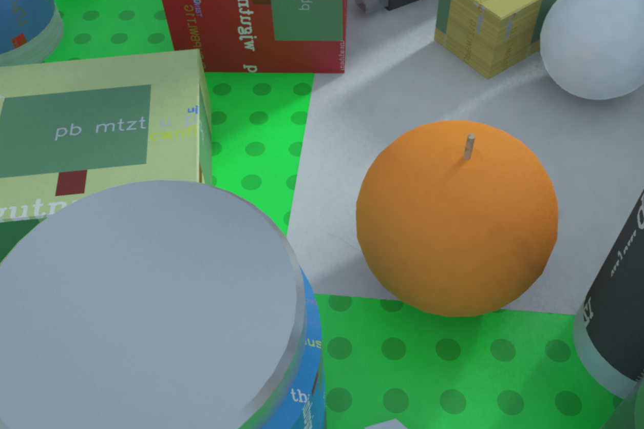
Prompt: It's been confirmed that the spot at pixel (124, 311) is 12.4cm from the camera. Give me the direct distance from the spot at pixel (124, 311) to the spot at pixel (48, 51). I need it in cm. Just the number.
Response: 18.9

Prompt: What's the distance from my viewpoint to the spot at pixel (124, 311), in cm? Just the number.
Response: 12.4

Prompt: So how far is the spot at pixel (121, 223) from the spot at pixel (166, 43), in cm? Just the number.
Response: 16.3

